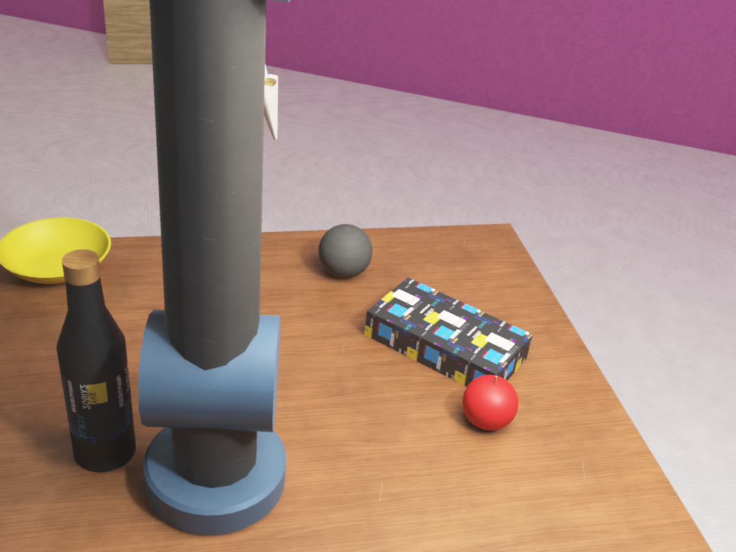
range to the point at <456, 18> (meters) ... 3.228
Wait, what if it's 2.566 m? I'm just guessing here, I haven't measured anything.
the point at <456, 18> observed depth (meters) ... 3.228
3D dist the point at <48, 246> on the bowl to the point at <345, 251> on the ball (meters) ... 0.392
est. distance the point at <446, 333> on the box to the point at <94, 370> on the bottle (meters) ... 0.409
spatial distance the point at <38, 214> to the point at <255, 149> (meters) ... 2.058
